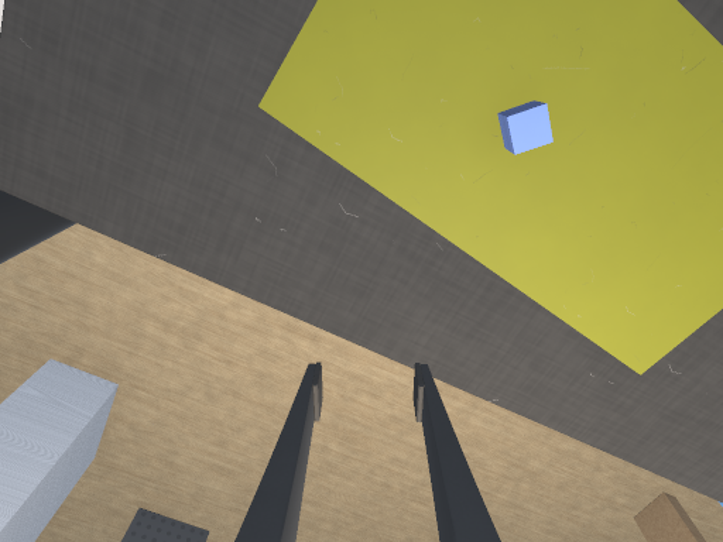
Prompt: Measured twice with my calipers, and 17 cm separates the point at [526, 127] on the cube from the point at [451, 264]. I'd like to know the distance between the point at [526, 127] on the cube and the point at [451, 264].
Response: 17 cm

